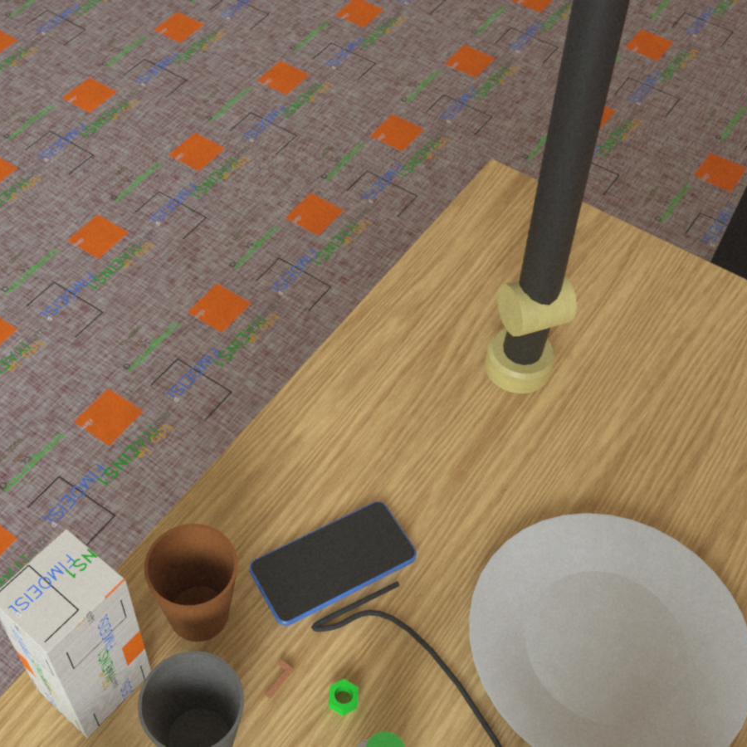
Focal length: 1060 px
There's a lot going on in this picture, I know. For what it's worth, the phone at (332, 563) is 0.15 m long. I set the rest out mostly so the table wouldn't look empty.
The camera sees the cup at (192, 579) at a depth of 0.99 m.
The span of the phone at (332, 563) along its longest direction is 0.15 m.
